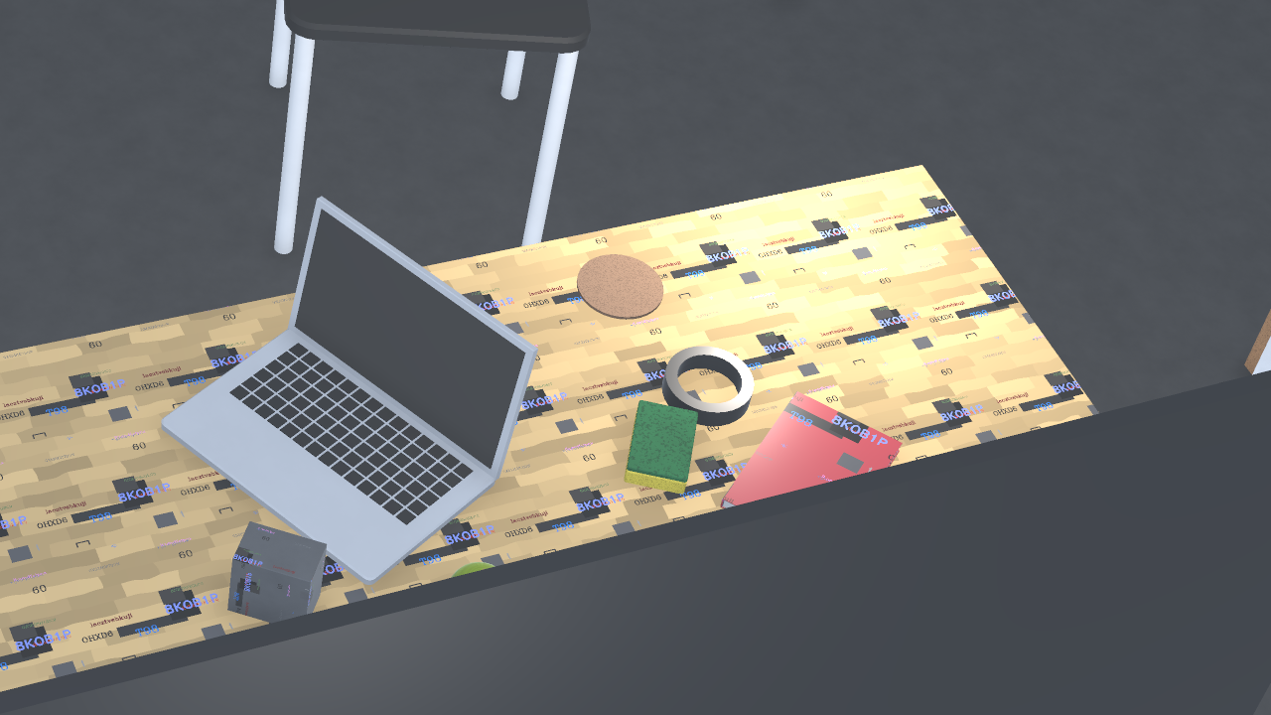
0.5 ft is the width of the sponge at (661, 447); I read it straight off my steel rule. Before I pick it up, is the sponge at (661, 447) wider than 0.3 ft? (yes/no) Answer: yes
